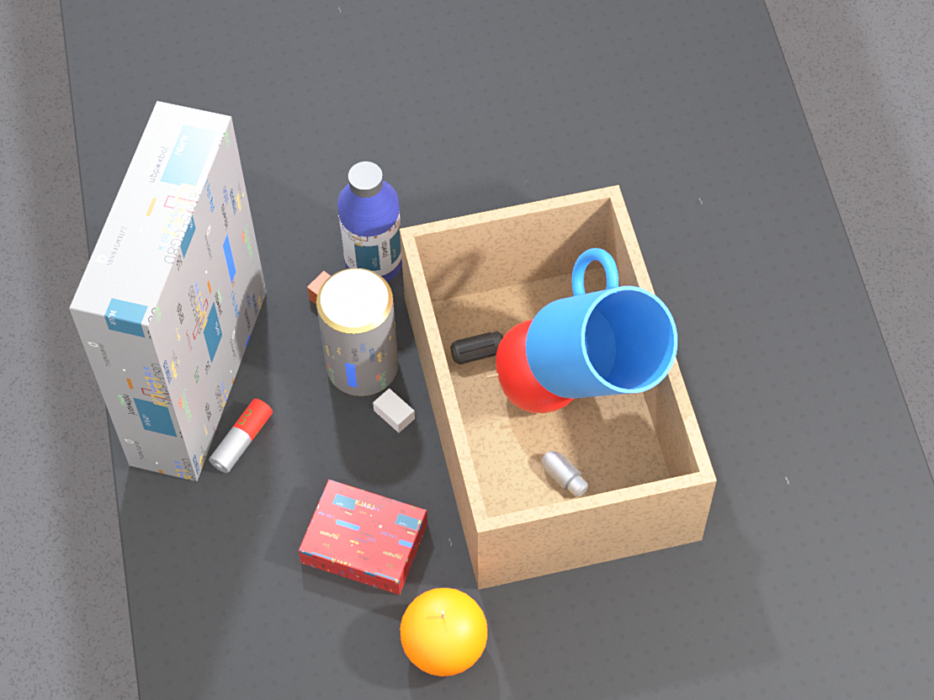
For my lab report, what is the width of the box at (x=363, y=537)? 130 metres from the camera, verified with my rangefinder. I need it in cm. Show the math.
130 metres can't be right, so I'll go by the picture.
Distance from the camera ≈ 160.0 cm
Edge pixels: (312, 519), (416, 553)
Size in the image = √((416 − 312)² + (553 − 519)²) = 109 px
Focal length ≈ 1870 px
True size = distance from the camera × size in the image ÷ focal length = 160.0 × 109 ÷ 1870 = 9.3 cm
